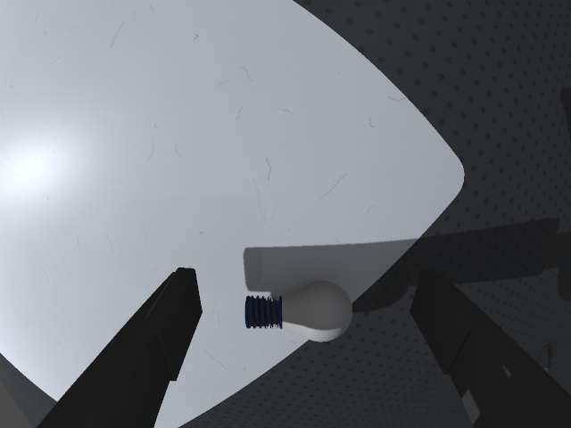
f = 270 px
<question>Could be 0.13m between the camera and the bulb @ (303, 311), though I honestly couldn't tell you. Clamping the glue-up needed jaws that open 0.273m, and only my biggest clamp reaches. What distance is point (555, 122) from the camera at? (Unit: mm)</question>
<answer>86 mm</answer>
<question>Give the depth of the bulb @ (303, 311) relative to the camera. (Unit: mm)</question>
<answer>94 mm</answer>
